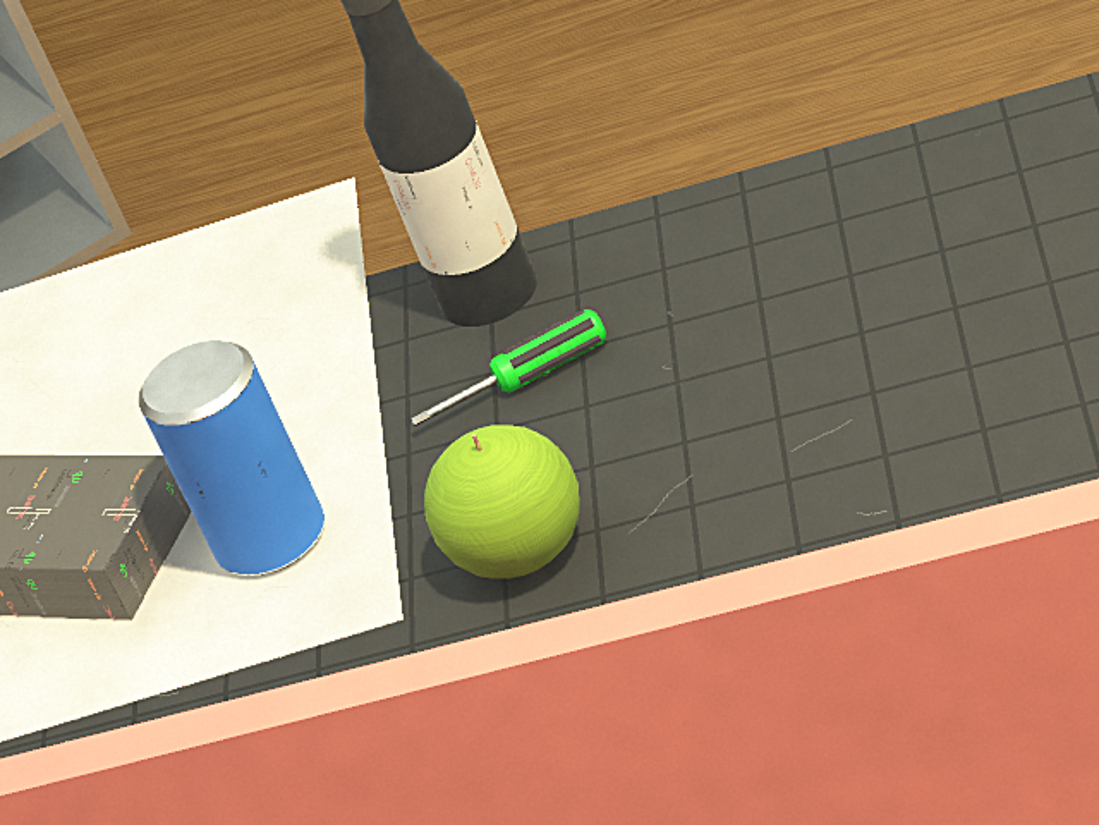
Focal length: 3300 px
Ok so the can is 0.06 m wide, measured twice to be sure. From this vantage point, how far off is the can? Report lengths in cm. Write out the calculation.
True span = 6.0 cm (as stated)
Edge pixels: (178, 485), (286, 431)
Apparent span = sqrt((286 - 178)^2 + (485 - 431)^2) = 121 px
Distance = focal length * true span / apparent span = 3300 * 6.0 / 121 = 163.6 cm
